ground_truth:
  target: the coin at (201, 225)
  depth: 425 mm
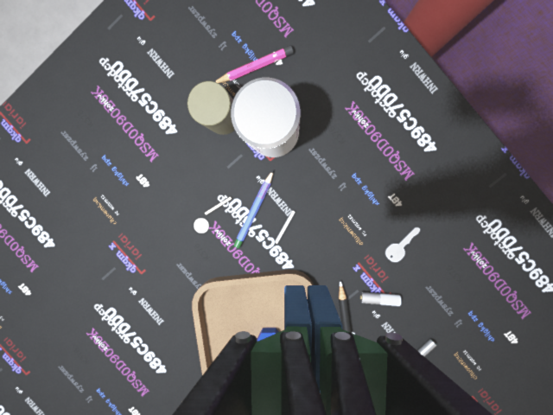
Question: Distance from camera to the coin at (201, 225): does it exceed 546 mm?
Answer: nope

